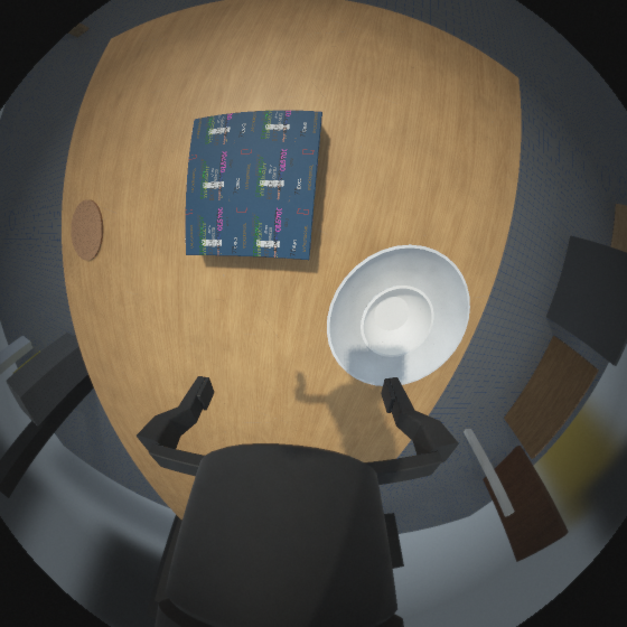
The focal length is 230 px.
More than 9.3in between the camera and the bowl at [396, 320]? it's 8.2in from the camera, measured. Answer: No.
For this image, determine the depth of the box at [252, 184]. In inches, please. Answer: Depth: 5.8in.
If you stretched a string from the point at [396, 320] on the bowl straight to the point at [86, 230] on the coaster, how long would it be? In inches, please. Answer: I get 14.5in.
